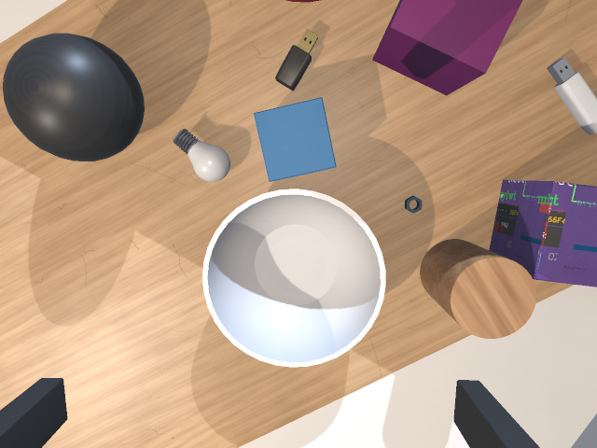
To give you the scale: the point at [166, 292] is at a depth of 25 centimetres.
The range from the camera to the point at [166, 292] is 25 centimetres.
